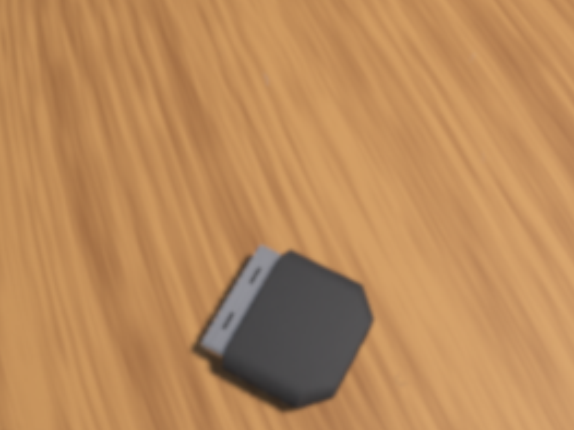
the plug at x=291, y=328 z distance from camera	14.6 cm
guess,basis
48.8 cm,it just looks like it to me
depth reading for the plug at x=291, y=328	14.6 cm
